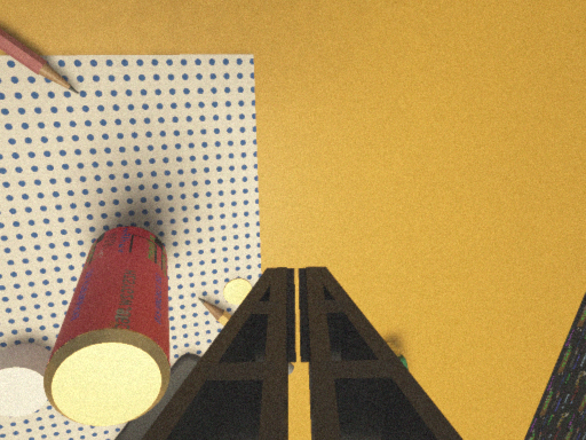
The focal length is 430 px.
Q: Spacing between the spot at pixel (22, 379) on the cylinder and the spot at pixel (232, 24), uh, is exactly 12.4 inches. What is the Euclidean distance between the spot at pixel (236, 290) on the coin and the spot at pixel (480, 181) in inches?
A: Approx. 10.3 inches
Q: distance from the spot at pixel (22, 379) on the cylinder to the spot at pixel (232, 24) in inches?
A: 12.4 inches
